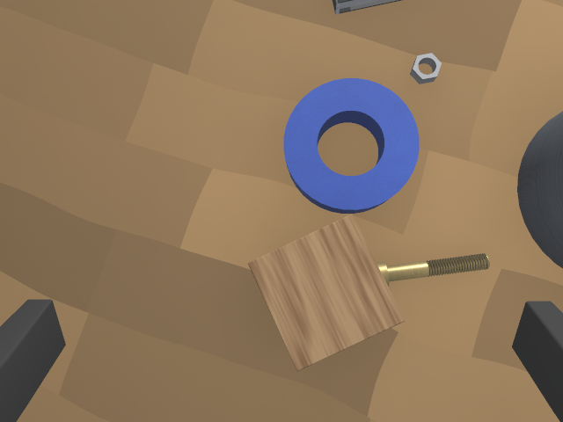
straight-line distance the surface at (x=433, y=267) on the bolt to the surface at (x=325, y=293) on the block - 65 millimeters
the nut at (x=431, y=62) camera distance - 224 millimeters
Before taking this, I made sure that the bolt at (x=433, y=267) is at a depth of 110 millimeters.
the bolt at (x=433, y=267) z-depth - 110 millimeters
